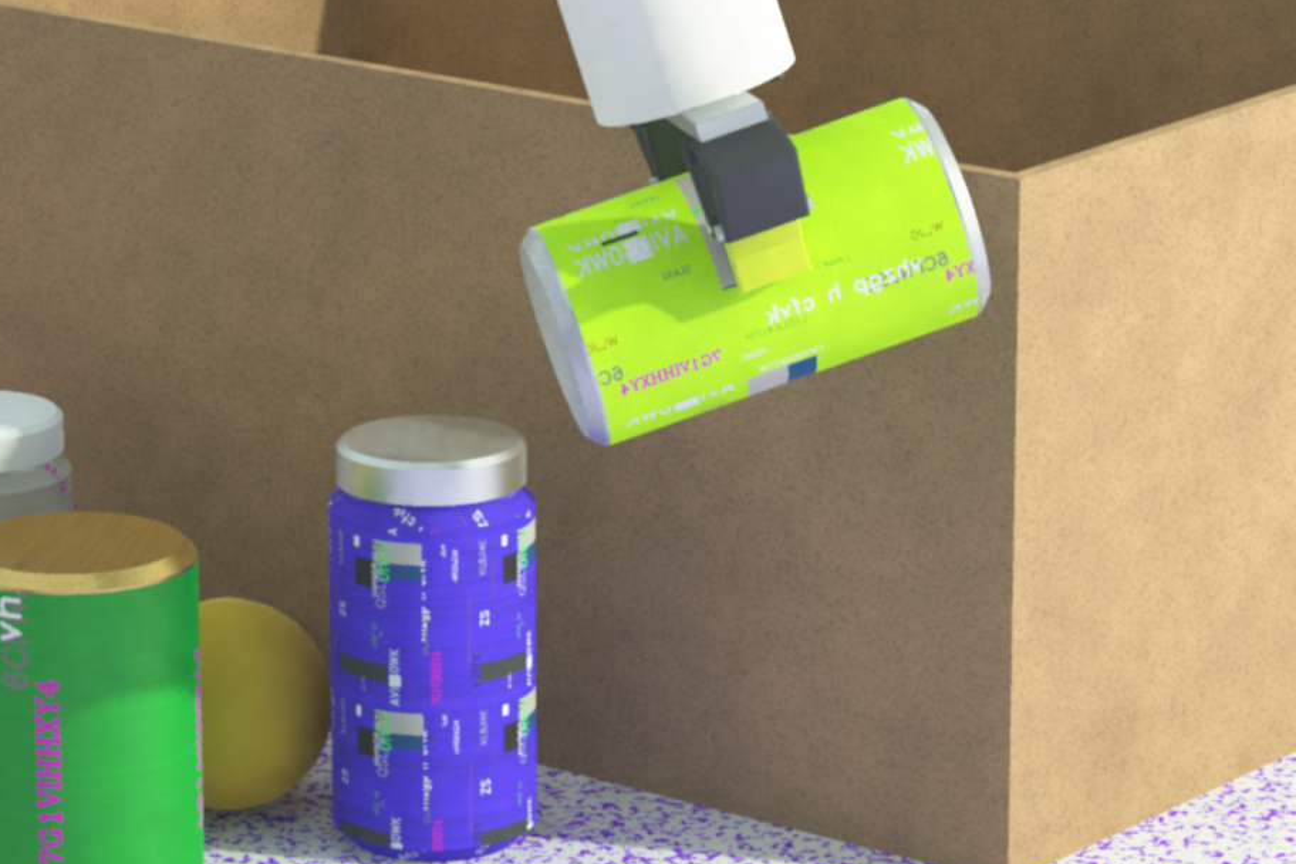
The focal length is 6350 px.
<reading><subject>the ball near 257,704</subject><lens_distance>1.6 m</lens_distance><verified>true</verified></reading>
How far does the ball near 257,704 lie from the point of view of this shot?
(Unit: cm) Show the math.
Distance = 160.0 cm, as given
There's nothing to calculate: the depth is 160.0 cm.
